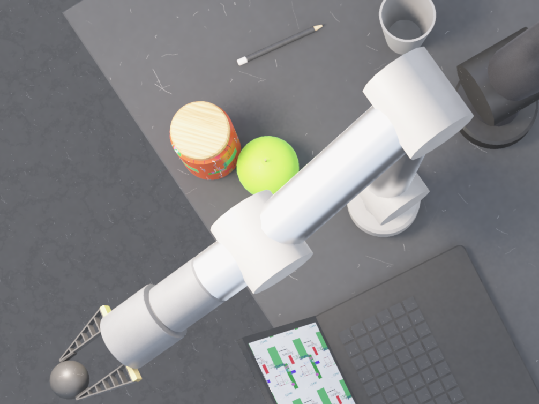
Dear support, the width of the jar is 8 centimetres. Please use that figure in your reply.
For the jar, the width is 8 centimetres.
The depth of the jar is 153 centimetres.
